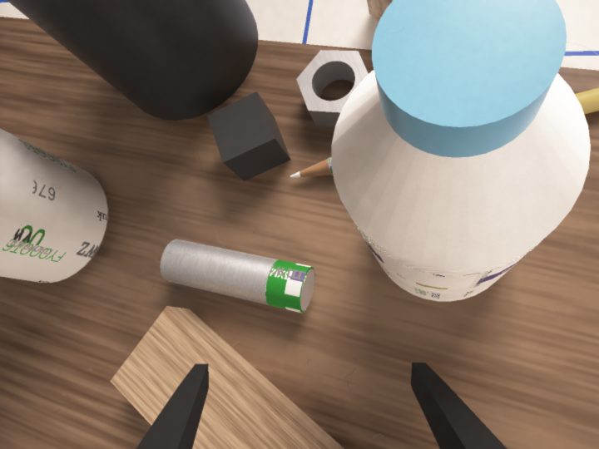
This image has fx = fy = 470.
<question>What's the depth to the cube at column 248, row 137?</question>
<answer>I'd estimate 0.216 m.</answer>
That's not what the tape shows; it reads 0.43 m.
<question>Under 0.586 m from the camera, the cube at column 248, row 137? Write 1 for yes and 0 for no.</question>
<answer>1</answer>
